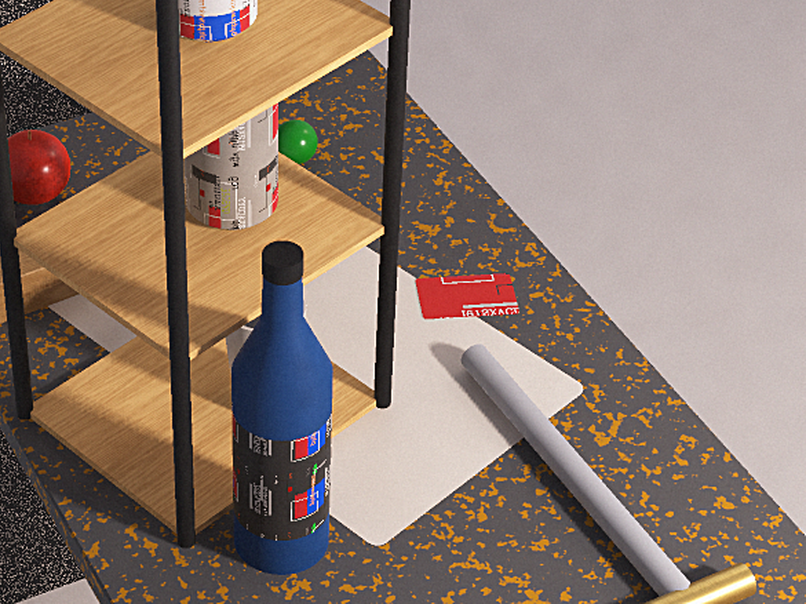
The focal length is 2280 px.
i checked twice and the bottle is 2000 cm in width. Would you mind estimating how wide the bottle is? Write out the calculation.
2000 cm can't be right, so I'll go by the picture.
Depth ≈ 170.4 cm
Opposite edges: (232, 407), (331, 407)
Size in pixels = 331 - 232 = 99 px
True size = depth × size in pixels / focal length = 170.4 × 99 / 2280 = 7.4 cm
